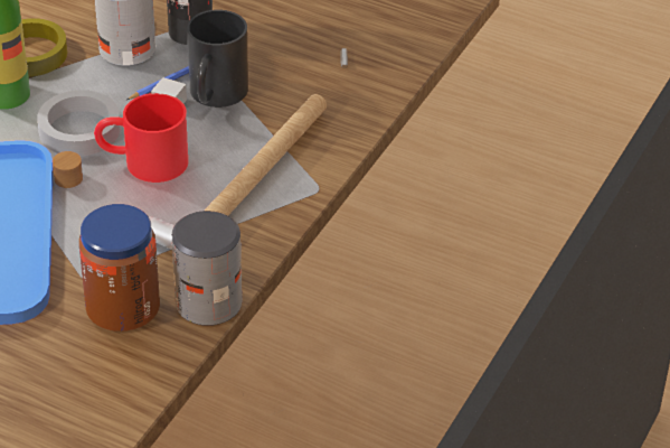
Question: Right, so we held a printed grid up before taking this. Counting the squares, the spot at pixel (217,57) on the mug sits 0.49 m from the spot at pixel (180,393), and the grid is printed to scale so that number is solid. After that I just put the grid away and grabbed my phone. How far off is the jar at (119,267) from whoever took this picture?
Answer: 1.85 m from the camera.

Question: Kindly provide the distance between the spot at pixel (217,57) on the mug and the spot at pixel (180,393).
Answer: Straight line: 0.49 m.

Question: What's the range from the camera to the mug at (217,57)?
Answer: The camera is 2.16 m from the mug at (217,57).

